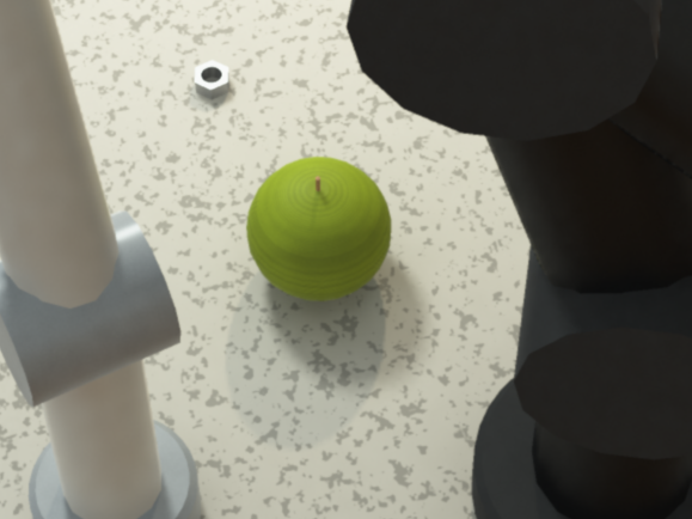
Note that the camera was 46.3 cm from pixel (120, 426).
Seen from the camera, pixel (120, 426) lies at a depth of 46.3 cm.
